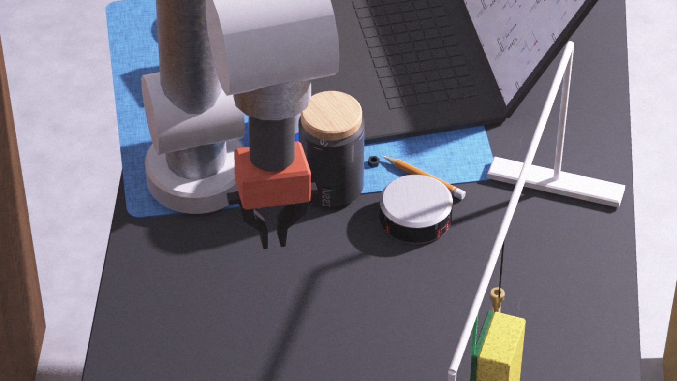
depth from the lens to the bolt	2.23 m
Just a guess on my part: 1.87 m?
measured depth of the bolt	2.23 m
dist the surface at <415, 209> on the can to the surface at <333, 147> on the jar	0.12 m
